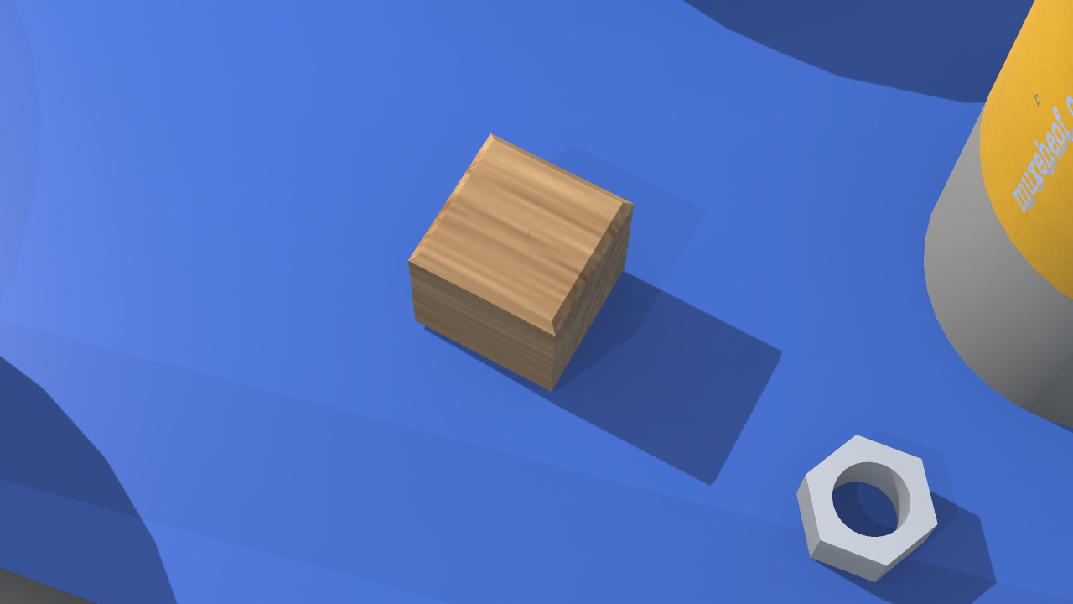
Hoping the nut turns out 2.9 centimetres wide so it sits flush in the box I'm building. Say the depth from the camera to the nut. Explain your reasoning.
True size: about 2.3 cm
Edge pixels: (809, 553), (921, 461)
Size in the image = sqrt((921 - 809)^2 + (553 - 461)^2) = 145 px
Focal length: about 1720 px
Distance = focal length * true size / size in the image = 1720 * 2.3 / 145 = 27.3 cm
